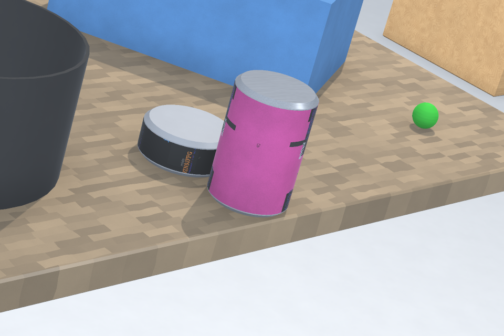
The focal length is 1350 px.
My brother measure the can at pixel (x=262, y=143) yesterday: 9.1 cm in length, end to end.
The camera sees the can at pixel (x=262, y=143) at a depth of 82.1 cm.
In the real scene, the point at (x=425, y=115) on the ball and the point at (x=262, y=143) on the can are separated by 26.2 cm, point to point.
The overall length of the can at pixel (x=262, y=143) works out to 9.1 cm.
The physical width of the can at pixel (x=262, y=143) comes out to 5.3 cm.
